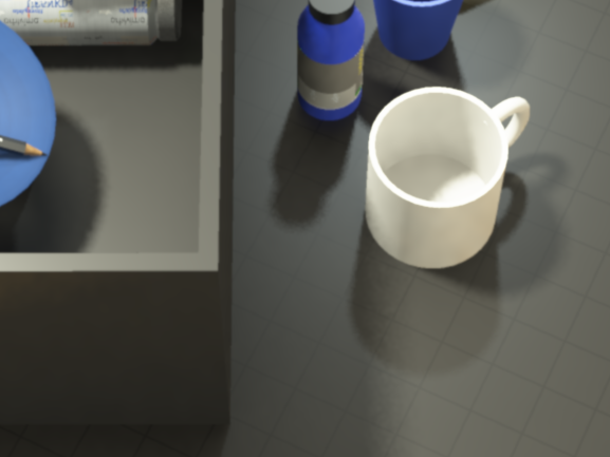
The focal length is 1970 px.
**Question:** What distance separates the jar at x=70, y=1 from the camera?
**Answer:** Approximately 131.8 centimetres

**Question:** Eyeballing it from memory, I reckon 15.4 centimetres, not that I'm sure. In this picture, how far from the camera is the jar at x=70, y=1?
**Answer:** Approximately 131.8 centimetres

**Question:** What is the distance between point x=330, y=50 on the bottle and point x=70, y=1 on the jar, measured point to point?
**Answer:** Approximately 18.5 centimetres

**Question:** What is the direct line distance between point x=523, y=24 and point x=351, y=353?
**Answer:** Approximately 28.1 centimetres

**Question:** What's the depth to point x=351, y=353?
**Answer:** Approximately 126.8 centimetres

